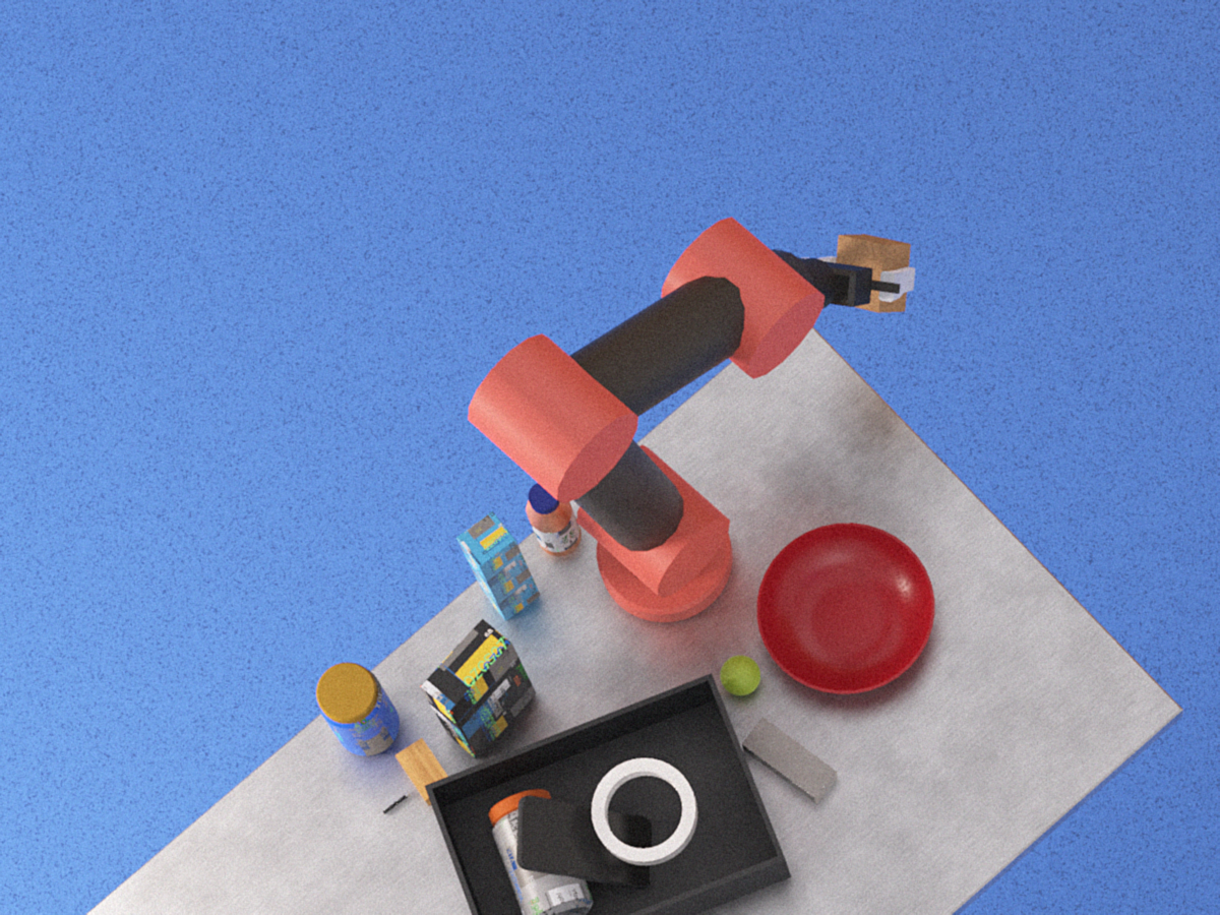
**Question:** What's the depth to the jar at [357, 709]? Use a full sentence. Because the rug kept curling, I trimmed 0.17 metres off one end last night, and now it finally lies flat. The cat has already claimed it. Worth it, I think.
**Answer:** Along the camera's viewing axis, the jar at [357, 709] is 4.18 metres out.

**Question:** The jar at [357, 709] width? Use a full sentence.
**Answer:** Measured across, the jar at [357, 709] comes to 0.06 metres.

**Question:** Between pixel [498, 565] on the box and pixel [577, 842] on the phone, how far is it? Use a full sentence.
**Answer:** Measured in 3D, the distance from pixel [577, 842] on the phone to pixel [498, 565] on the box is 0.28 metres.

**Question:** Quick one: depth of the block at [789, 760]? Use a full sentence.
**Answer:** The camera sees the block at [789, 760] at a depth of 4.22 metres.

